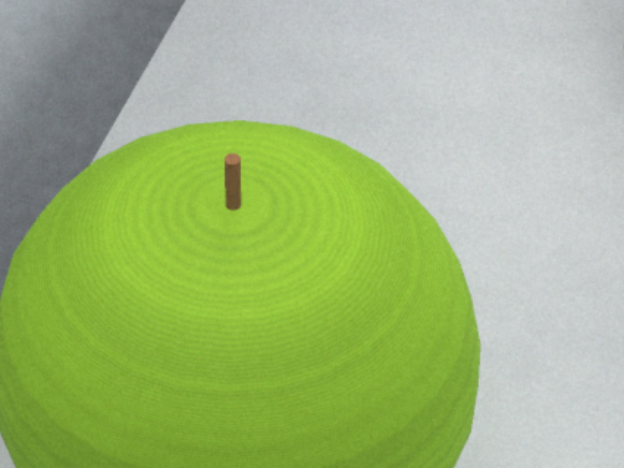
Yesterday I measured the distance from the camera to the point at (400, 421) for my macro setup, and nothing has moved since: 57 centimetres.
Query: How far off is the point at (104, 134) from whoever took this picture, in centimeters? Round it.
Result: 68 centimetres
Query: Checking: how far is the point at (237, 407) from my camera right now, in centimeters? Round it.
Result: 56 centimetres
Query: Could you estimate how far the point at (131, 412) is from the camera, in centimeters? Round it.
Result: 56 centimetres
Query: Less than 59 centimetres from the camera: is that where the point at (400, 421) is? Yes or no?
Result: yes
